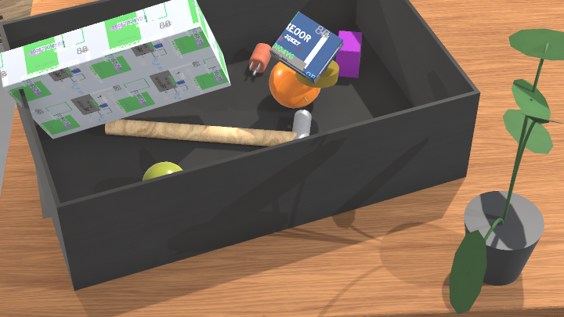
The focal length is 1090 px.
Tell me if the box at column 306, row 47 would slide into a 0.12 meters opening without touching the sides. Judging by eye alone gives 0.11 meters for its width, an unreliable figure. Yep
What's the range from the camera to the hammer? Roughly 1.68 meters
